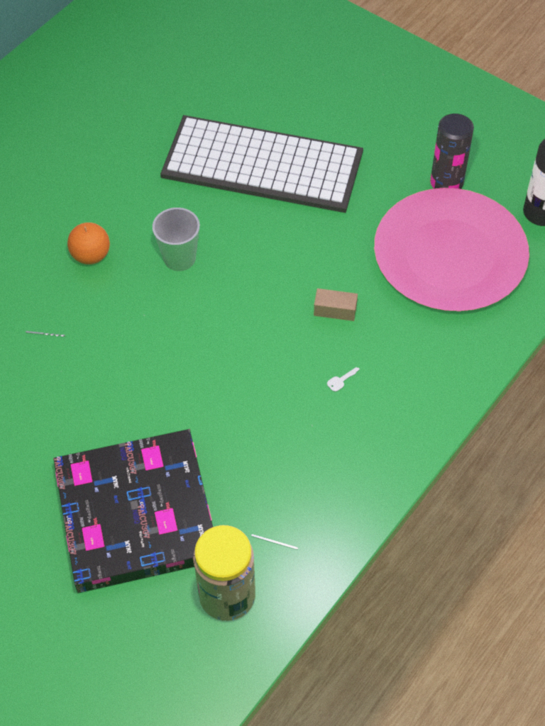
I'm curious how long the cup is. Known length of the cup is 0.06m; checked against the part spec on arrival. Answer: The span of the cup along its longest direction is 0.06m.
